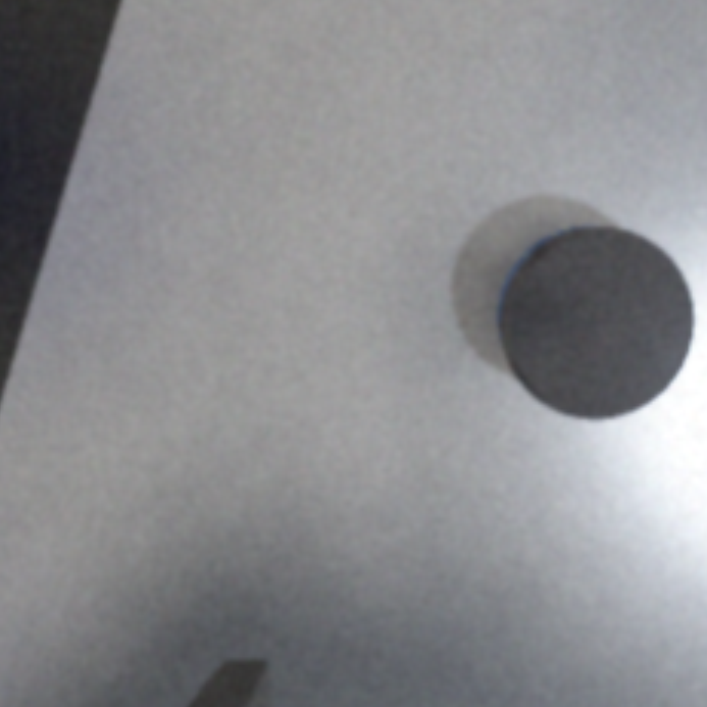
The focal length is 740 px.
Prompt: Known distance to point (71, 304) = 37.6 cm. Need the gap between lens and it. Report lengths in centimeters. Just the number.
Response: 37.6

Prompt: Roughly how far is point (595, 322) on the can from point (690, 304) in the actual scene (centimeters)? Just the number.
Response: 4.2

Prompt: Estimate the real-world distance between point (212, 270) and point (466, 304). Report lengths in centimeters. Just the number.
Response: 12.1

